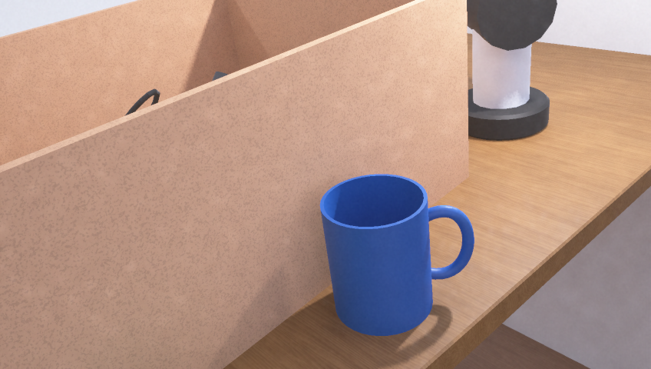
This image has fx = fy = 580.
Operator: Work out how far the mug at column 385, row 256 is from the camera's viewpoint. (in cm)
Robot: Its depth is about 43.9 cm.
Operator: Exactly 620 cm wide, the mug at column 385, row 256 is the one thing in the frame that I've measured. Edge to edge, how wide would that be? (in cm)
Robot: 620 cm can't be right. It looks like about 12 cm.
